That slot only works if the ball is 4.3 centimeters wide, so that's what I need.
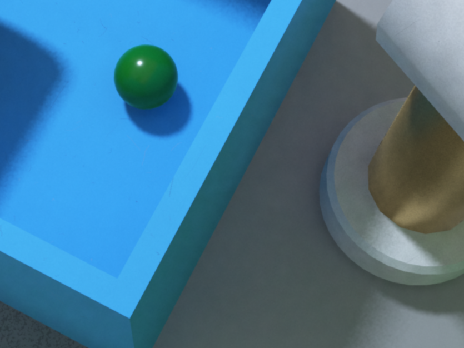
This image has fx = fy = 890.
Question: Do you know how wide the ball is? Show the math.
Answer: Depth ~ 57.9 cm
Endpoints: (114, 76), (177, 76)
Apparent size = 177 - 114 = 63 px
True size = depth * apparent size / focal length = 57.9 * 63 / 890 = 4.1 cm
